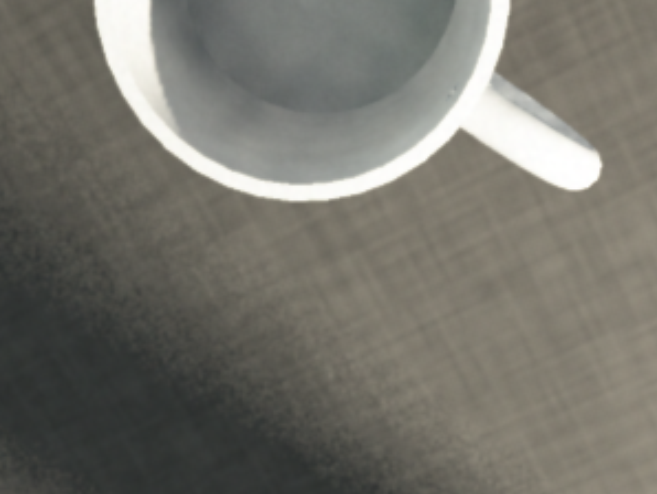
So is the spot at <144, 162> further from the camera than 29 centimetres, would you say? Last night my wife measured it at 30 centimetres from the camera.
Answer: yes
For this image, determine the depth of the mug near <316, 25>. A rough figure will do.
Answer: 28 centimetres
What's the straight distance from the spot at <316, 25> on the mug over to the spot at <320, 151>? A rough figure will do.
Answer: 5 centimetres
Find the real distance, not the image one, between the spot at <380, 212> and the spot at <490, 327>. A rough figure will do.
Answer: 5 centimetres
